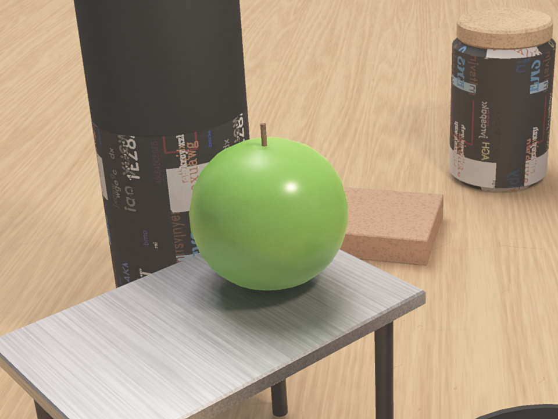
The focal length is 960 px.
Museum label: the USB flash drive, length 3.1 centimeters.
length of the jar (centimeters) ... 14.8
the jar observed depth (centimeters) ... 74.1
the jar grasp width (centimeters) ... 7.9
